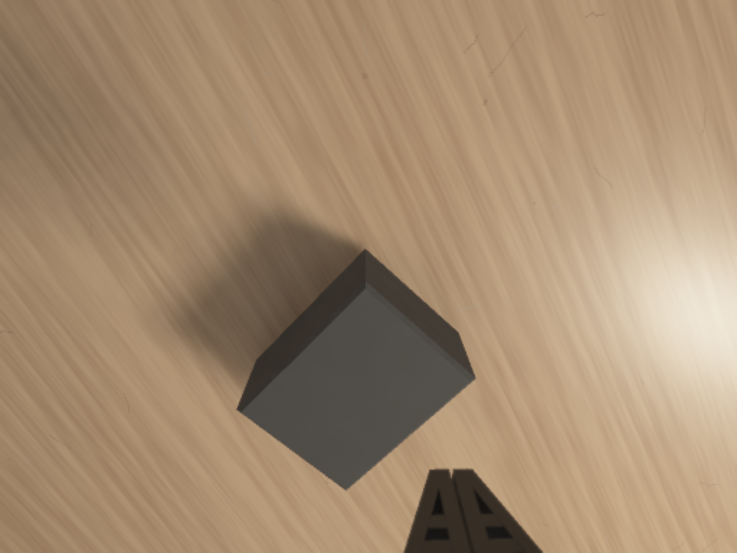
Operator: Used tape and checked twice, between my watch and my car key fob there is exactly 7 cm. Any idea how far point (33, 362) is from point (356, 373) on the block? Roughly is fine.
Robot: 13 cm.
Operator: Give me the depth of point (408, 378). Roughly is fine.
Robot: 17 cm.
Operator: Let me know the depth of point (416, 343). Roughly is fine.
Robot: 16 cm.
